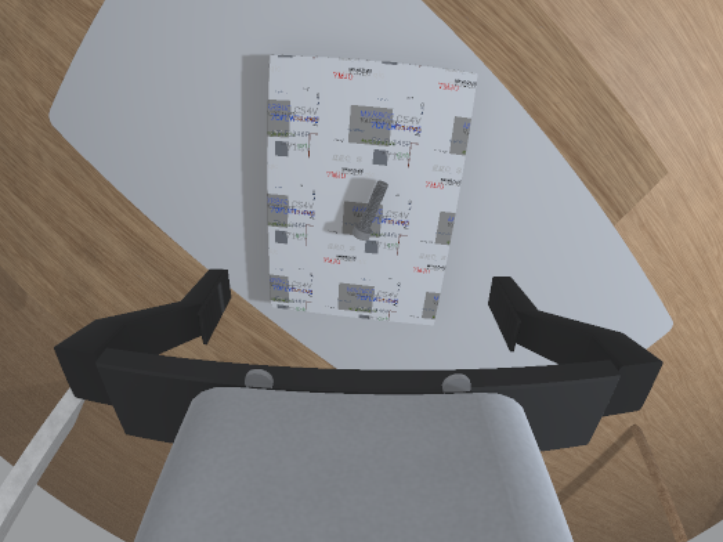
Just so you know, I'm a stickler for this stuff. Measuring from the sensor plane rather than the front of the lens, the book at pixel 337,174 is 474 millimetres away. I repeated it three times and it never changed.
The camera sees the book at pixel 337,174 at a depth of 474 millimetres.
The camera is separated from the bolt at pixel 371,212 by 476 millimetres.
